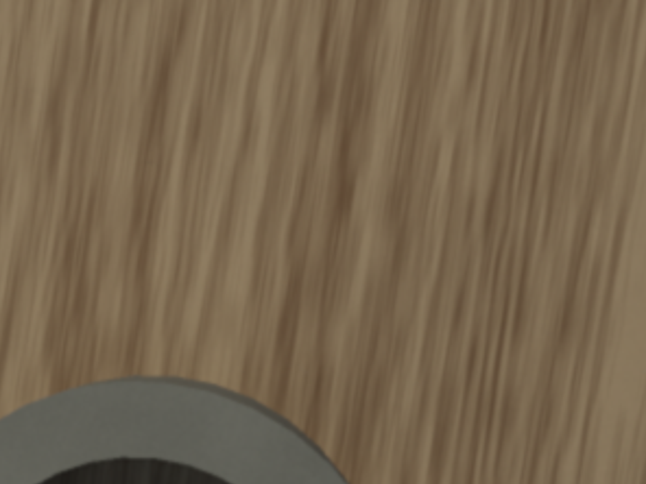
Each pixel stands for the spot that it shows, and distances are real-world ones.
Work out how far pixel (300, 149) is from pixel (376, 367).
approx. 0.05 m
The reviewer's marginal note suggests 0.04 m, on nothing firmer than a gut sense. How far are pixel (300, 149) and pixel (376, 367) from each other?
approx. 0.05 m
